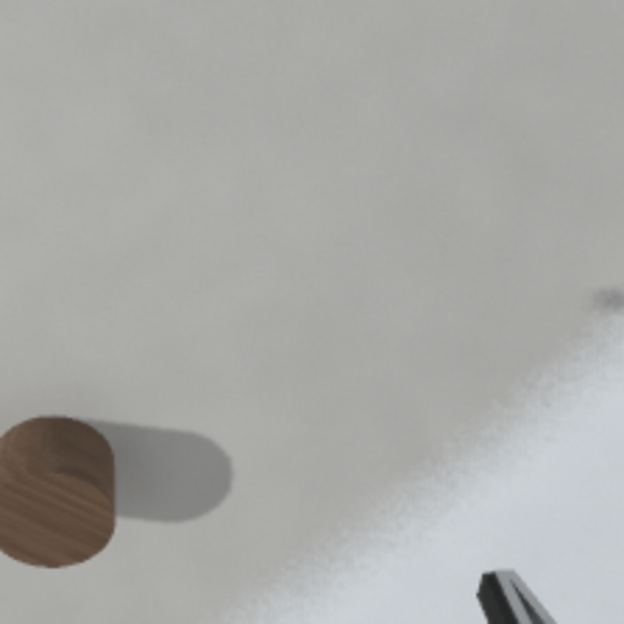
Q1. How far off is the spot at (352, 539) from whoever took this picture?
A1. Approximately 29.5 centimeters

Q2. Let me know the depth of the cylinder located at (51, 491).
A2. Approximately 24 centimeters

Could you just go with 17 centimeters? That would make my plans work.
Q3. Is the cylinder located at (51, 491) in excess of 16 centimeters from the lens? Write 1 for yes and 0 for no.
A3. 1

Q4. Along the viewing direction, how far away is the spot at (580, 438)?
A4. Approximately 28.7 centimeters

